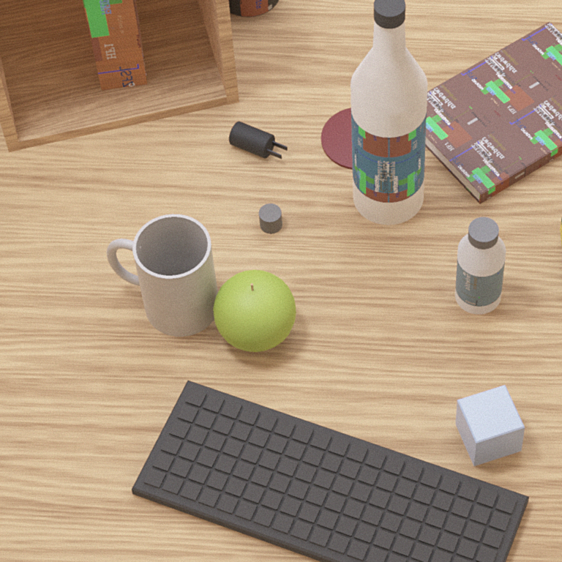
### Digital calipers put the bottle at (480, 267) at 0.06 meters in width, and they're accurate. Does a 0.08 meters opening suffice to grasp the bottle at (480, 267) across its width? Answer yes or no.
Yes

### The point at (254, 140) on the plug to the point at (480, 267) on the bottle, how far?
0.4 meters

